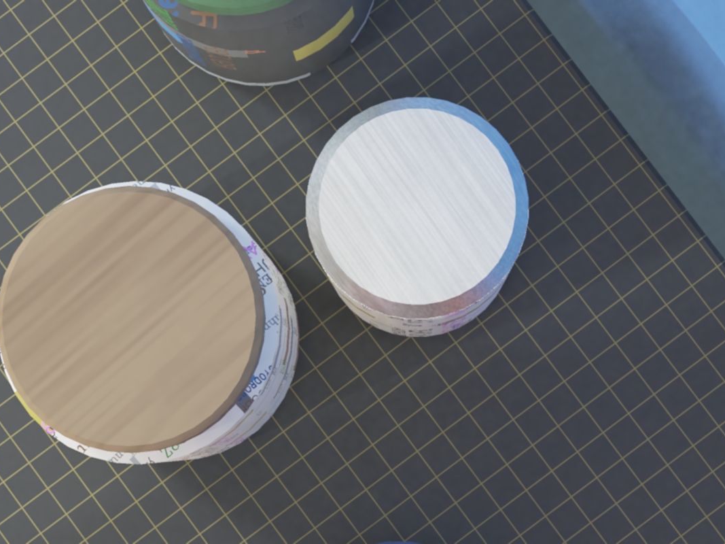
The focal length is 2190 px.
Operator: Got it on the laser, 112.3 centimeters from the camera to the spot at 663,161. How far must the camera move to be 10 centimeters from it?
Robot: 102.3 centimeters
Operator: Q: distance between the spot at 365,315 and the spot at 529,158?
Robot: around 12.7 centimeters
